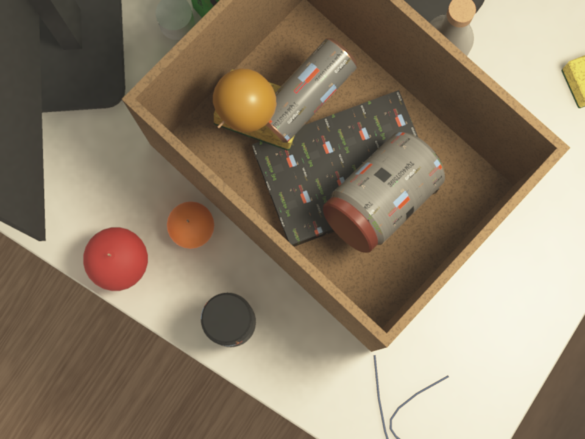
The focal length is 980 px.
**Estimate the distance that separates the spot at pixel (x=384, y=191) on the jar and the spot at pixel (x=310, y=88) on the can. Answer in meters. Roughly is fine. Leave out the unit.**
0.15

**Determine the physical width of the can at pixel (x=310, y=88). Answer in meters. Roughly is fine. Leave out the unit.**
0.05

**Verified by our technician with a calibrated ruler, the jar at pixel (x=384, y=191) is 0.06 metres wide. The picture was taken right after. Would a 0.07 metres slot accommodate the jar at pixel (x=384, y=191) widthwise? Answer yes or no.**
yes

